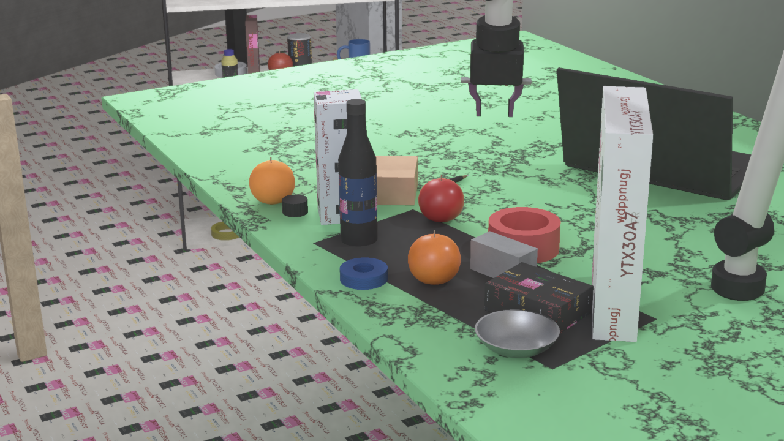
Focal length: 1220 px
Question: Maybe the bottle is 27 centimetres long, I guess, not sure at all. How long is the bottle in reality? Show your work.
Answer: Depth ≈ 190.6 cm
Edges: (356, 98), (359, 245)
Span in the image = sqrt((359 - 356)^2 + (245 - 98)^2) = 147 px
Actual span = depth * span in the image / focal length = 190.6 * 147 / 1220 = 23.0 cm
